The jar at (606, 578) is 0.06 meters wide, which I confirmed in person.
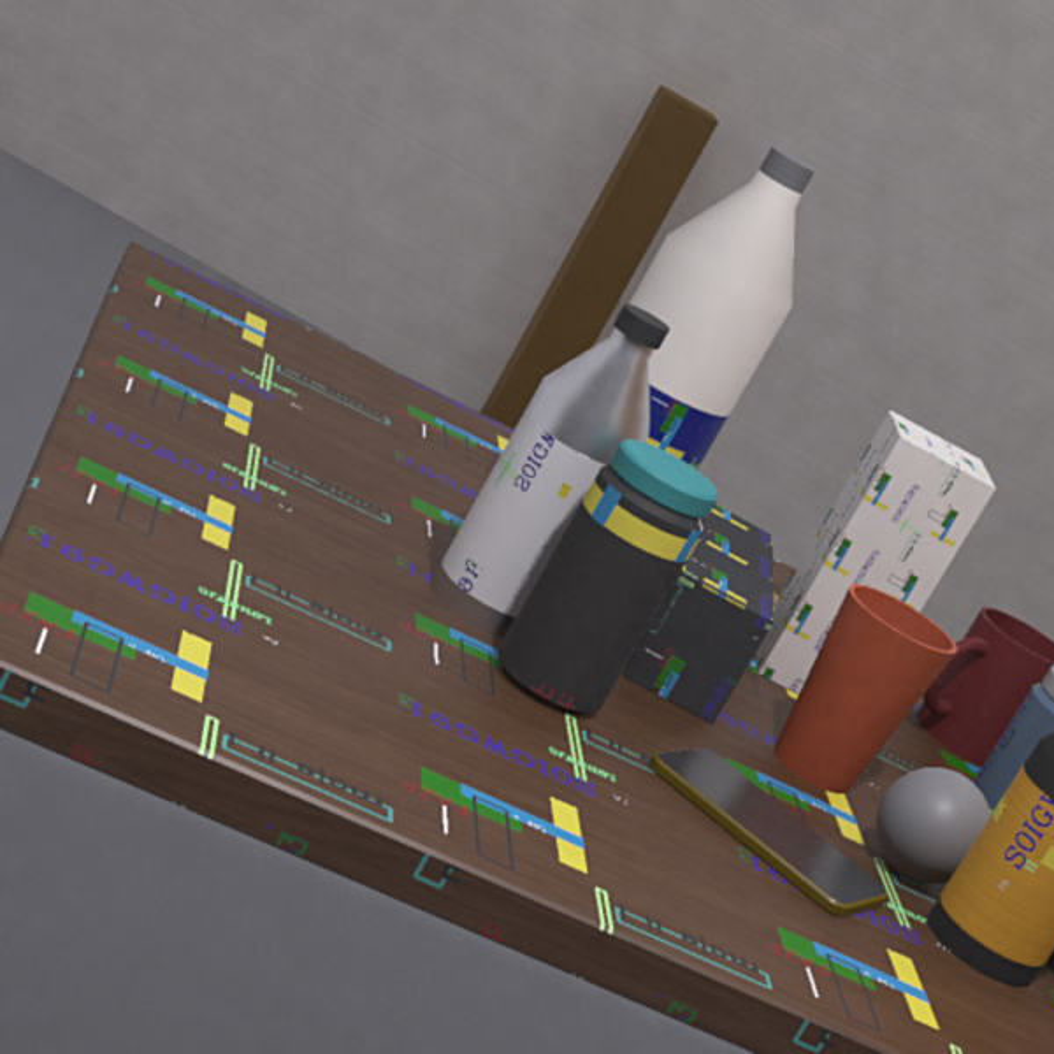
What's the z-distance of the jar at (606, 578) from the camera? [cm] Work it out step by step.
Real size ≈ 6.0 cm (given)
Edges: (555, 550), (658, 608)
Size in the image = √((658 - 555)² + (608 - 550)²) = 118 px
Focal length ≈ 2440 px
Distance = focal length · real size / size in the image = 2440 · 6.0 / 118 = 124.1 cm
